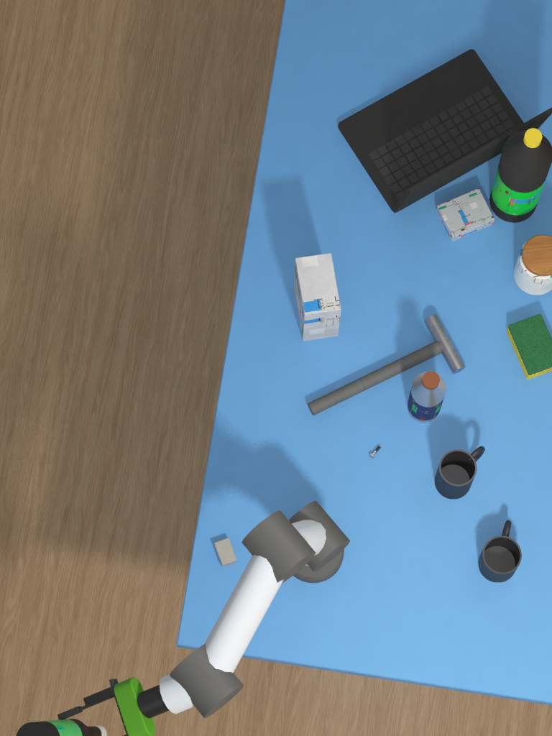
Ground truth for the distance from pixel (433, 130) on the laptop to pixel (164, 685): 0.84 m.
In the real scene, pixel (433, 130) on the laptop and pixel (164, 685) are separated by 0.84 m, point to point.
